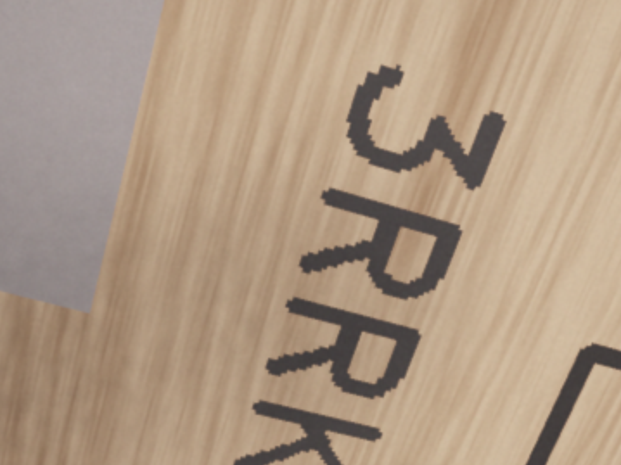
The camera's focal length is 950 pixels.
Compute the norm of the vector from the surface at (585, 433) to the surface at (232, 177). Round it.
Roughly 8 cm.

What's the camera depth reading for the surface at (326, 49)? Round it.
Roughly 14 cm.

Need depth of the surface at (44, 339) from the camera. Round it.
Roughly 16 cm.

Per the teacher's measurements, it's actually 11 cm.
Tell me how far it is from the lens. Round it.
11 cm.

